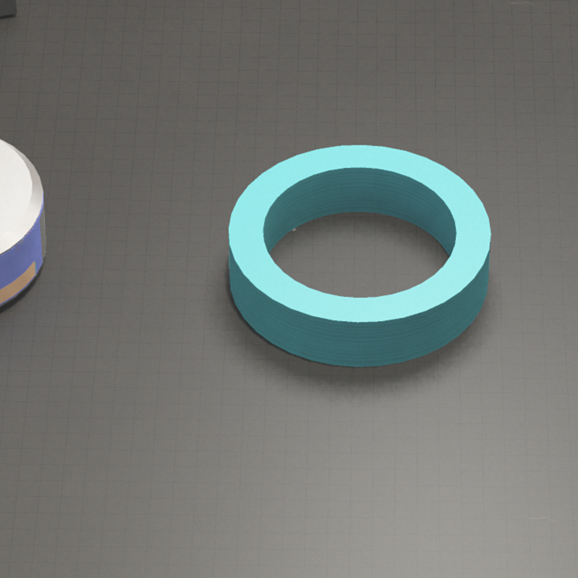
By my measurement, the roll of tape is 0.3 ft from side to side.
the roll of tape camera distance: 4.2 ft
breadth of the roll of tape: 0.3 ft
